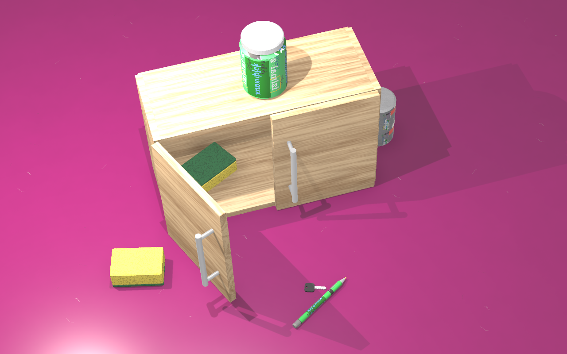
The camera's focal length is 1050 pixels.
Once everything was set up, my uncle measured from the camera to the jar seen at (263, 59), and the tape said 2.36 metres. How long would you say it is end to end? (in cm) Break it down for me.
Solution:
Depth ≈ 236.0 cm (given)
Edge pixels: (261, 20), (266, 98)
Size in the image = √((266 - 261)² + (98 - 20)²) = 78 px
Actual size = depth × size in the image / focal length = 236.0 × 78 / 1050 = 17.5 cm
